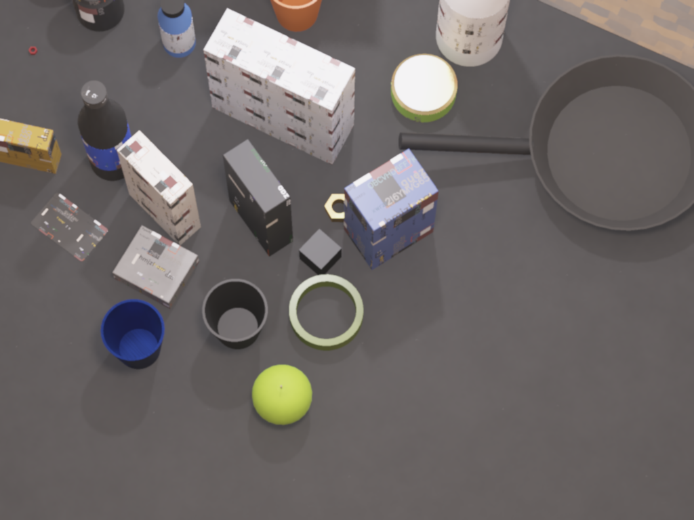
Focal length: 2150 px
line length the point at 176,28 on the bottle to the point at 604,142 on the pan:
0.57m
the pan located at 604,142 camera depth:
2.79m
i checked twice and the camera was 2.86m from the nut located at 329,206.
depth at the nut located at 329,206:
2.86m
